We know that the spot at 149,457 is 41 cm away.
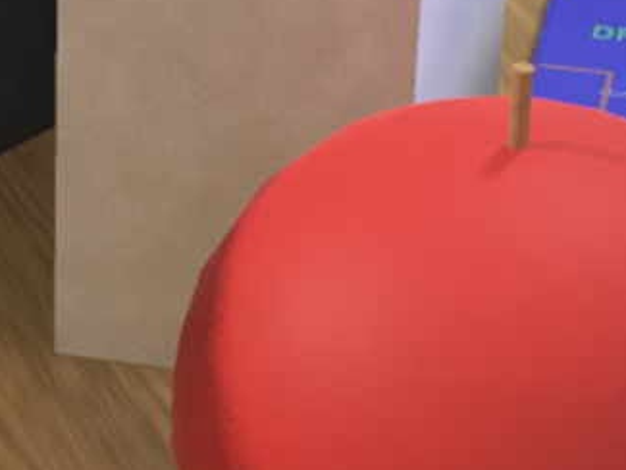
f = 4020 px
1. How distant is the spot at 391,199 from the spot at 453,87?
It comes to 9 cm.
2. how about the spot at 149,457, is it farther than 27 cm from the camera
Yep.
